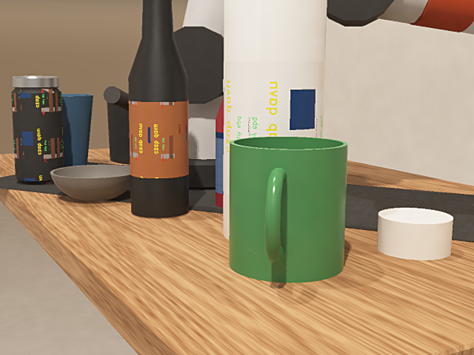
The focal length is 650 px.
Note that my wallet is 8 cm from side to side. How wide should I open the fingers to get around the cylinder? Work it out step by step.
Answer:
Depth ≈ 53.1 cm
Edges: (377, 231), (451, 236)
Apparent size = √((451 - 377)² + (236 - 231)²) = 74 px
Physical size = depth × apparent size / focal length = 53.1 × 74 / 650 = 6.0 cm
